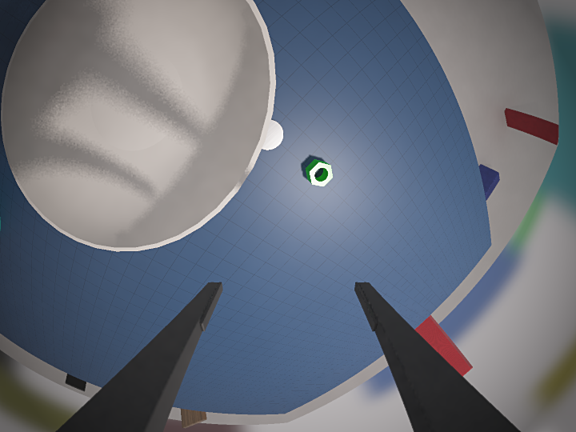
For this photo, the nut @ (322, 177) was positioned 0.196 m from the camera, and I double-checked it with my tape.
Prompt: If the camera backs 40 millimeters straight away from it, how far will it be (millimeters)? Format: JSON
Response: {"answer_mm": 236}

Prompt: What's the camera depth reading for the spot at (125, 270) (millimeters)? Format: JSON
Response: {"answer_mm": 187}

